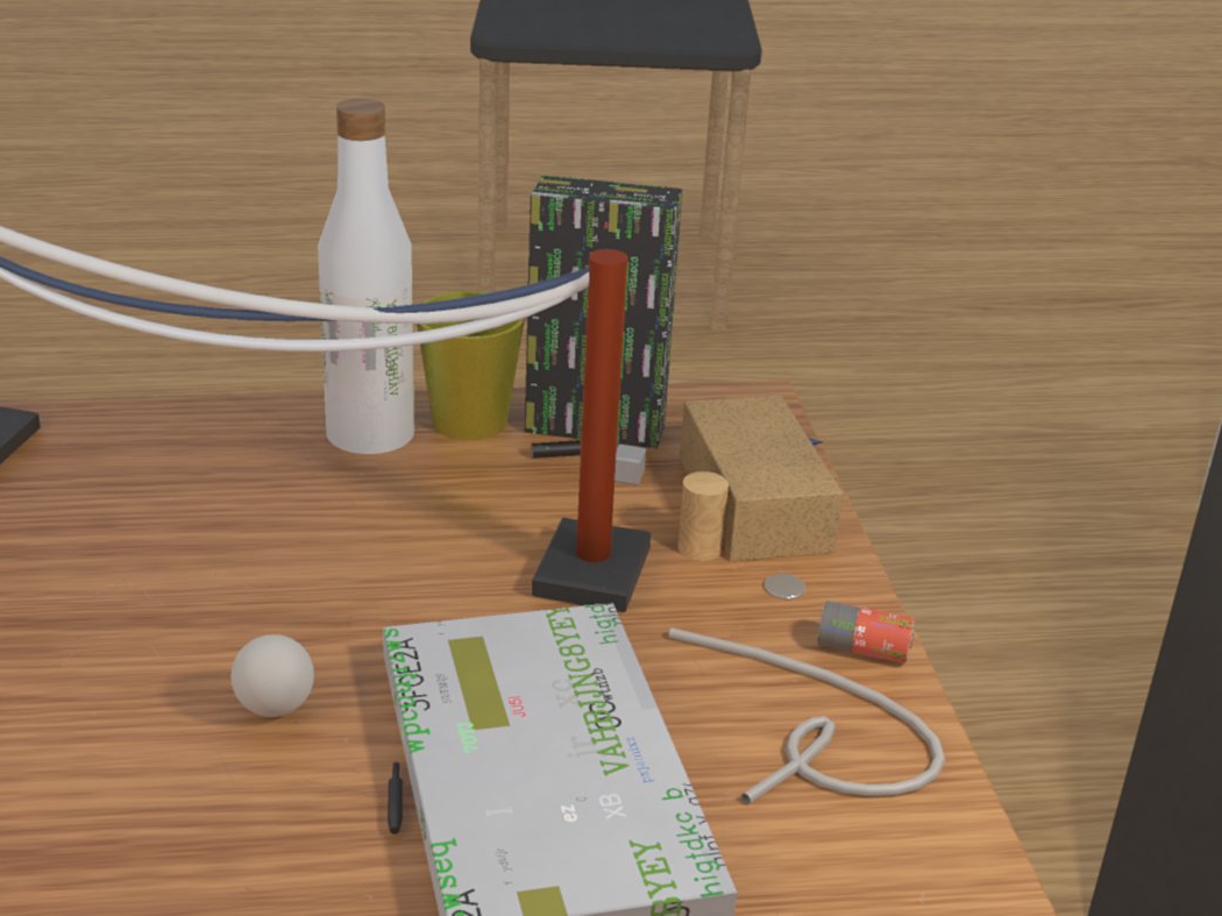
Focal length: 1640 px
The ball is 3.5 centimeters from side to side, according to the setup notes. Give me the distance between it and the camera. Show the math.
Real size = 3.5 cm (as stated)
Endpoints: (232, 675), (313, 675)
Apparent size = 313 - 232 = 81 px
Distance from the camera = focal length * real size / apparent size = 1640 * 3.5 / 81 = 70.9 cm
